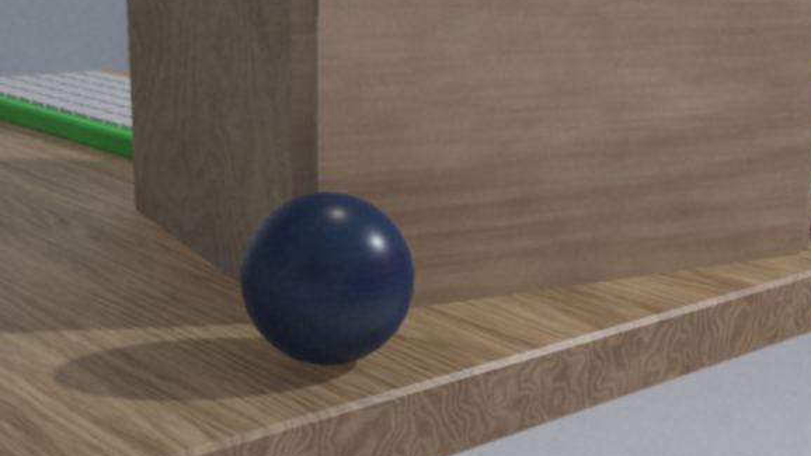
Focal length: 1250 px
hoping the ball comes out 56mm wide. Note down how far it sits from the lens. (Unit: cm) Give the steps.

Actual size: about 5.4 cm
Edges: (242, 279), (413, 279)
Size in pixels = 413 - 242 = 171 px
Depth = focal length * actual size / size in pixels = 1250 * 5.4 / 171 = 39.5 cm
